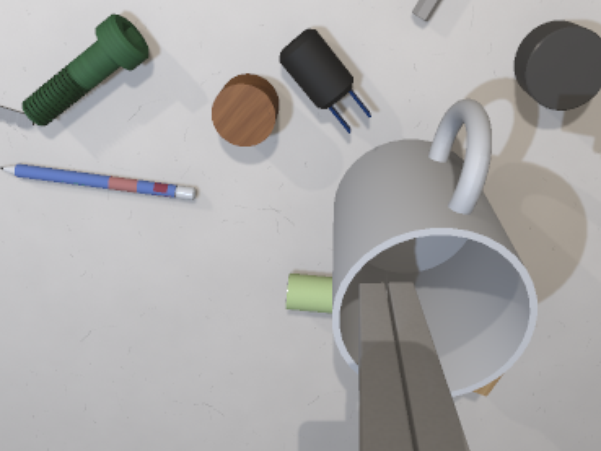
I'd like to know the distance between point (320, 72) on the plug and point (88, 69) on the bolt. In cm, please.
Approximately 11 centimetres.
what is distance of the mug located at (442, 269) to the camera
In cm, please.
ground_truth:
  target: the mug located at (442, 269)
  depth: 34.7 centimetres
34.7 centimetres.
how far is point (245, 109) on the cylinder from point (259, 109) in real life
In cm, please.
Approximately 0.7 centimetres.
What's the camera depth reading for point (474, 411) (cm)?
Approximately 40.3 centimetres.
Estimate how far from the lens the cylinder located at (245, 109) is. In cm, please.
Approximately 30.1 centimetres.
